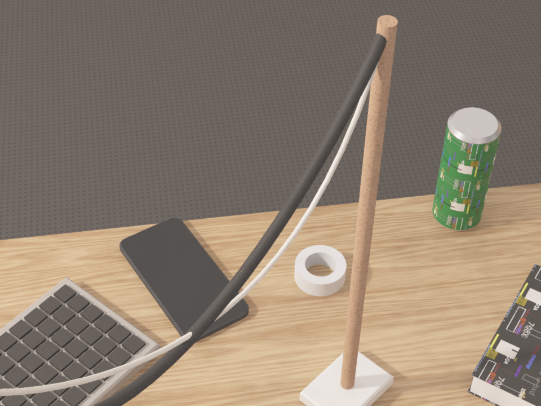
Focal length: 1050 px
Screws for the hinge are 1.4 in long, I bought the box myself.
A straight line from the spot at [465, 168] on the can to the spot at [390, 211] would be 4.7 in long.
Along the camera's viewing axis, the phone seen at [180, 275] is 41.7 in out.
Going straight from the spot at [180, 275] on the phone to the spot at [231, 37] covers 57.2 in.
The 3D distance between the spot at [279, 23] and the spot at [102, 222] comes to 28.6 in.
